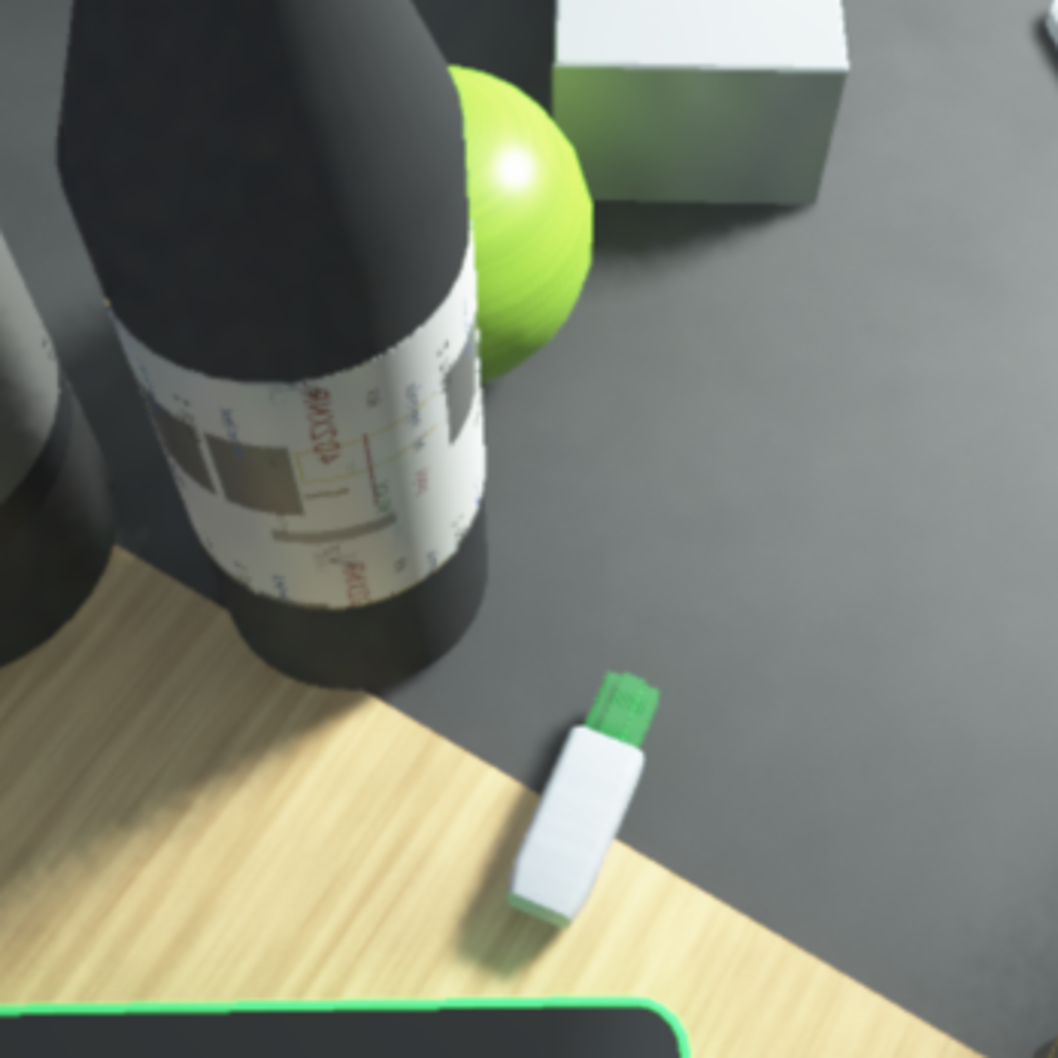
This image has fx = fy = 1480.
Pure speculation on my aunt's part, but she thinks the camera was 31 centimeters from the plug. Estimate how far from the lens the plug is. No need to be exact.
29 centimeters.
